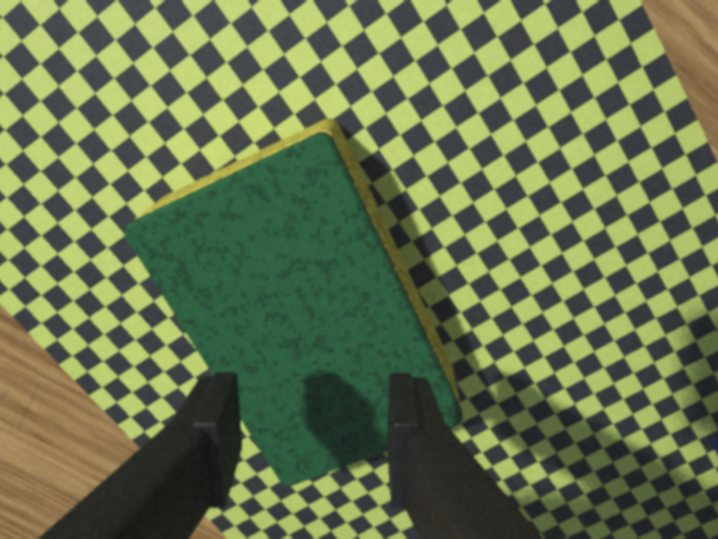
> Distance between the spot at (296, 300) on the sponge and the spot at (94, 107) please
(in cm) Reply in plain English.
Measured in 3D, the distance from the spot at (296, 300) on the sponge to the spot at (94, 107) is 9.3 cm.
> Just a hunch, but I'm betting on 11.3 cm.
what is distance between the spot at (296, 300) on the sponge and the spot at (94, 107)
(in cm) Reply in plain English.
The distance from the spot at (296, 300) on the sponge to the spot at (94, 107) is 9.3 cm.
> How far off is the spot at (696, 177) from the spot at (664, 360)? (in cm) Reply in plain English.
Between the spot at (664, 360) and the spot at (696, 177), the distance is 6.9 cm.
